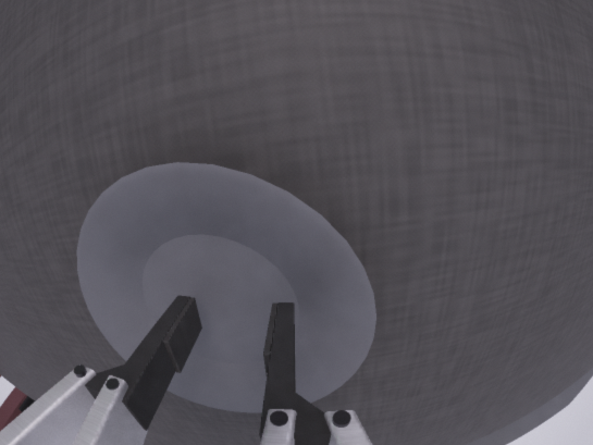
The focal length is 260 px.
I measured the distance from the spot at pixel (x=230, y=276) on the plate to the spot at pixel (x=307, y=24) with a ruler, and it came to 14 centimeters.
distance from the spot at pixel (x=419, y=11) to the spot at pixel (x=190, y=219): 16.3 centimeters
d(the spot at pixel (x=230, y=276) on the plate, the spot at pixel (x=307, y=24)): 14 centimeters
